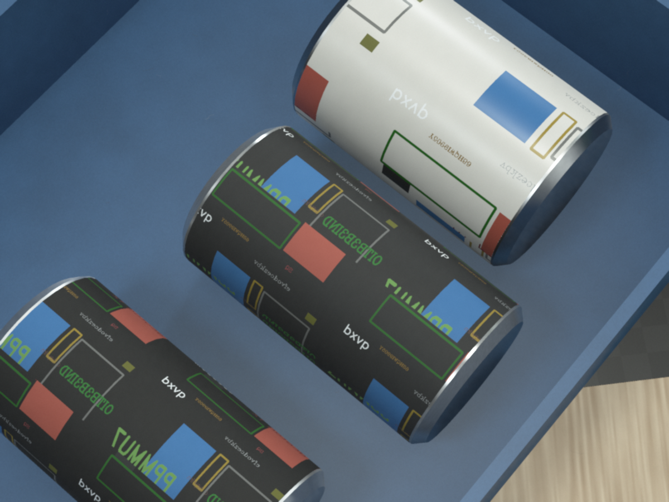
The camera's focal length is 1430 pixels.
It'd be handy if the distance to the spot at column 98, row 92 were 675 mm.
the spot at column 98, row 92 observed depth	617 mm.
